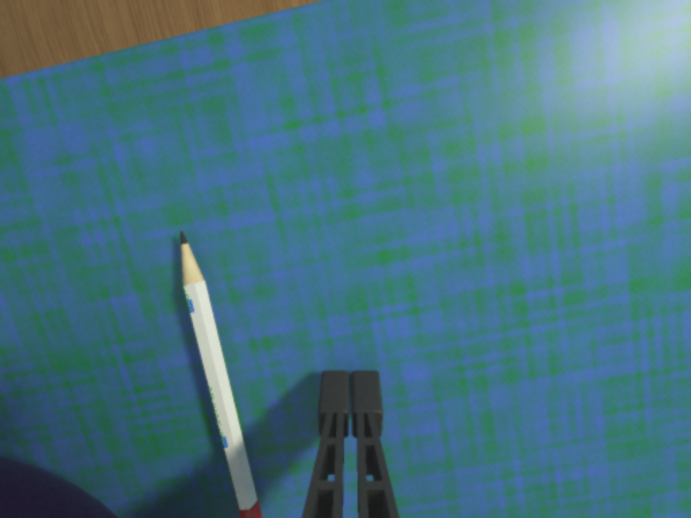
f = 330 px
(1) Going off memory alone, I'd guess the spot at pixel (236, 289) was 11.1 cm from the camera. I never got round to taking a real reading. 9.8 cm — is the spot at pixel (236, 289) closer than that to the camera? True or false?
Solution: false
